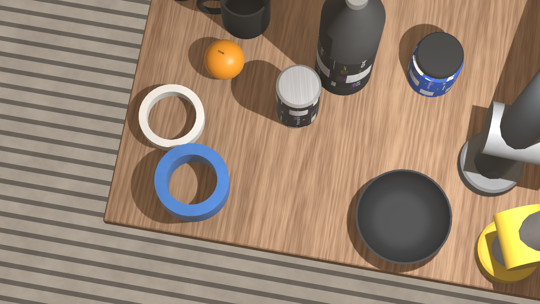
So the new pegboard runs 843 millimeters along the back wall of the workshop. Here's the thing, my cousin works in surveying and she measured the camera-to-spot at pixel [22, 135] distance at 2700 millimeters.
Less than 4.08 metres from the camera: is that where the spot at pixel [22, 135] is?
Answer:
yep
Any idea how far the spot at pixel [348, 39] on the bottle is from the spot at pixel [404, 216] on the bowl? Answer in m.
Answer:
approx. 0.36 metres
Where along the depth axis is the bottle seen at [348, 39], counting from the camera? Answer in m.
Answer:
approx. 1.72 metres
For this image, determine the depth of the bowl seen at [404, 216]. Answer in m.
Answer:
approx. 1.93 metres
